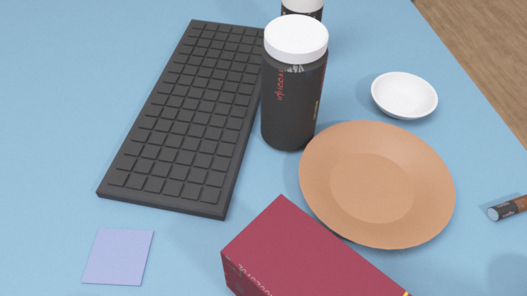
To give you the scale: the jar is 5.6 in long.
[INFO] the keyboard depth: 16.9 in.
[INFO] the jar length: 5.6 in.
